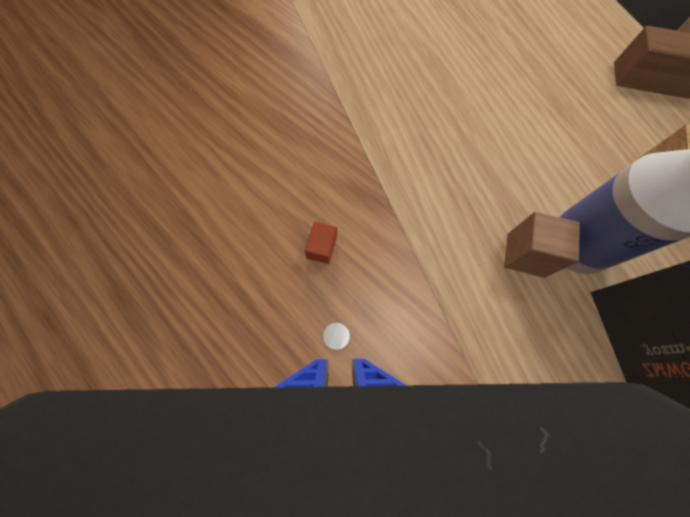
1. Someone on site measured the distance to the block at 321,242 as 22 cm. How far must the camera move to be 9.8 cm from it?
That would be 12.2 cm.
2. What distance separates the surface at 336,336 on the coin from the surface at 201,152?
A straight line from the surface at 336,336 on the coin to the surface at 201,152 would be 18.8 cm long.
